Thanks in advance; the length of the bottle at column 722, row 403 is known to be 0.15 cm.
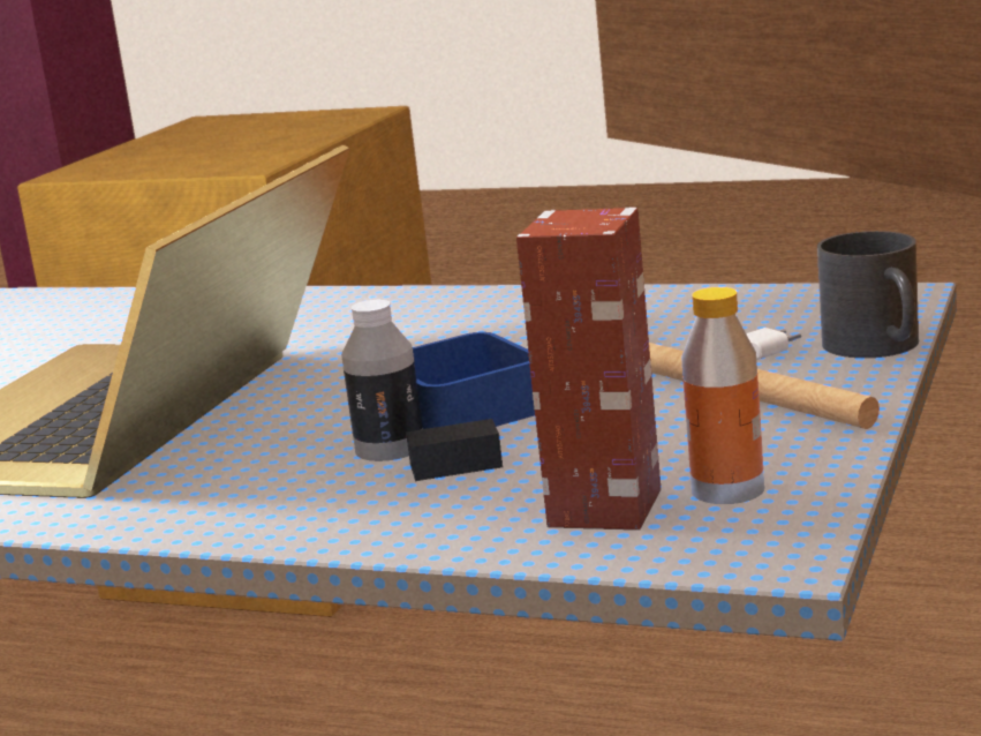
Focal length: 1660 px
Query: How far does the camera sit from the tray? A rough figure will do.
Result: 1.32 m
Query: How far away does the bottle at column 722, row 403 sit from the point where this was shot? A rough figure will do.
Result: 1.12 m
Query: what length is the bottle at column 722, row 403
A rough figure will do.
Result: That 0.15 cm doesn't fit this picture. I'd estimate 0.15 m.
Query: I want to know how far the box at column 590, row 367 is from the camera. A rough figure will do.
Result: 1.09 m
